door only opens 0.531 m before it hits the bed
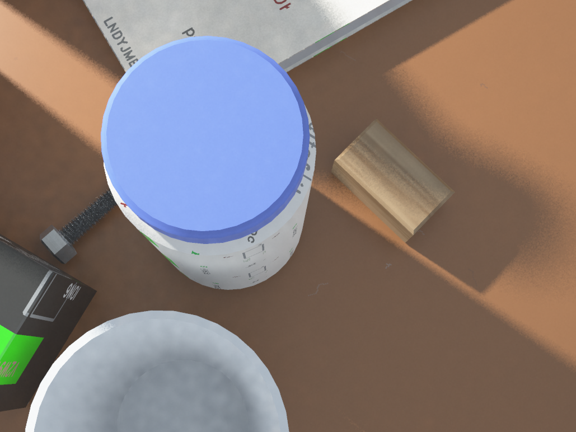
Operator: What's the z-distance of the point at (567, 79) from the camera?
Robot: Close to 0.428 m.
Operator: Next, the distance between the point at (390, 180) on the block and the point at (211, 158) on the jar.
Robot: I get 0.144 m.
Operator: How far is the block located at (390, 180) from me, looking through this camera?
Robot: Approximately 0.39 m.
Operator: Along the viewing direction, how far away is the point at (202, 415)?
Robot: It's roughly 0.395 m from the lens.
